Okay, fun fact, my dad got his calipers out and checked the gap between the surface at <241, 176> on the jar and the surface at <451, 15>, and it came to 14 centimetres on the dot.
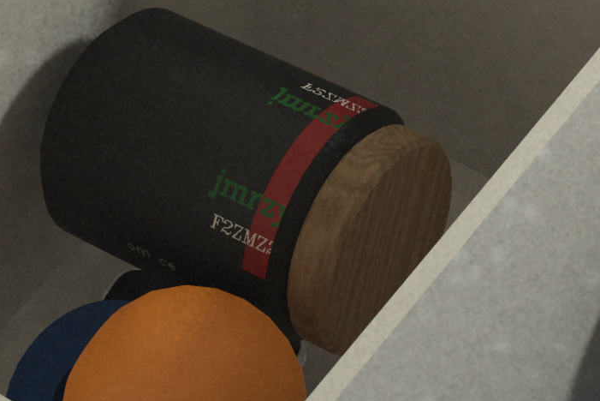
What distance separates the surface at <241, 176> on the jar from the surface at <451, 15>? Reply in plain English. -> I get 14 centimetres.
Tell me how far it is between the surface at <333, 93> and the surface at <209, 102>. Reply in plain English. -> I get 3.9 centimetres.
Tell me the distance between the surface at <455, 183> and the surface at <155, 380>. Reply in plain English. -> I get 25.3 centimetres.
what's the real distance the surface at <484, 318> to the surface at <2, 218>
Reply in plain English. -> 22.3 centimetres
